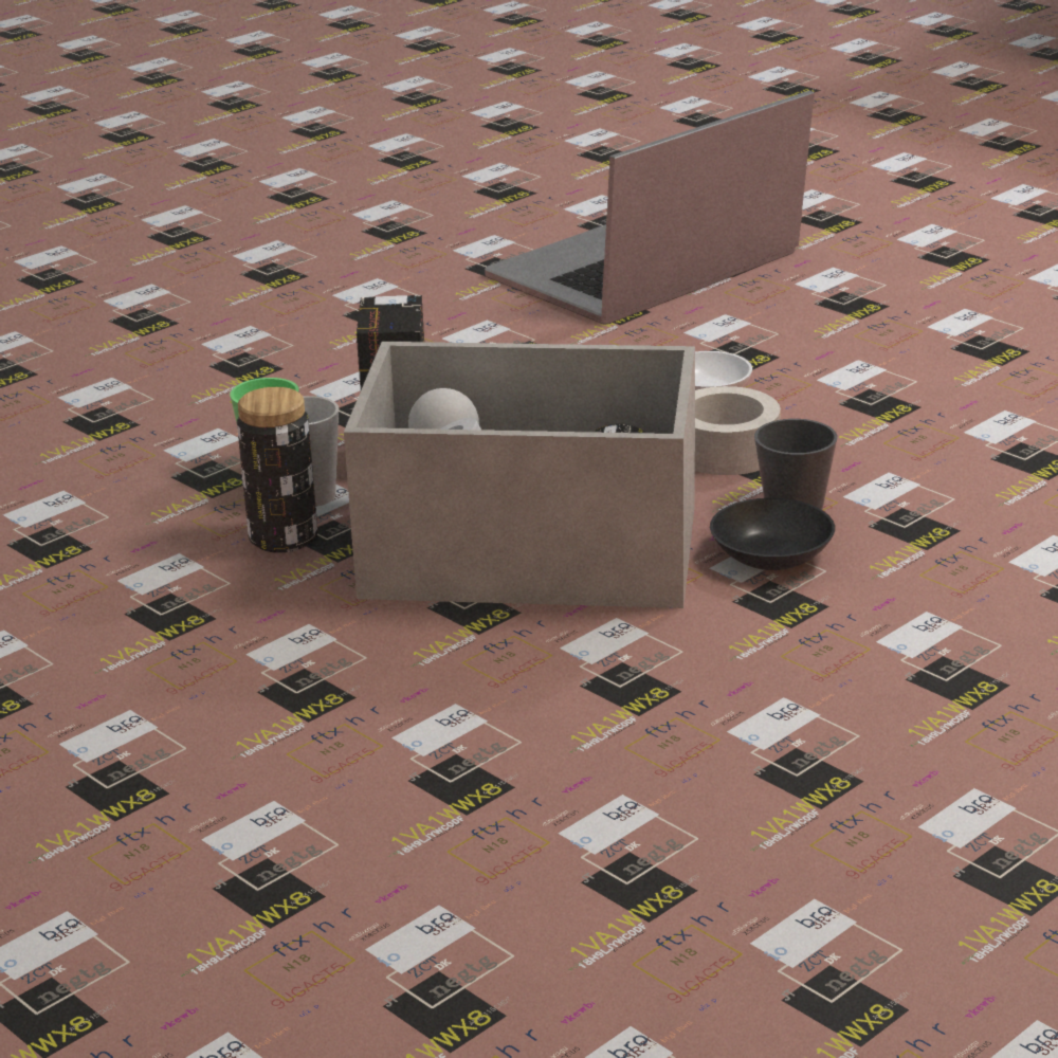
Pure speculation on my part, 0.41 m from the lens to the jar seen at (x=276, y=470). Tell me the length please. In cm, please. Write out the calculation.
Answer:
Depth ≈ 217.2 cm
Opposite edges: (269, 387), (284, 551)
Size in pixels = √((284 - 269)² + (551 - 387)²) = 165 px
Focal length ≈ 2300 px
Actual size = depth × size in pixels / focal length = 217.2 × 165 / 2300 = 15.6 cm
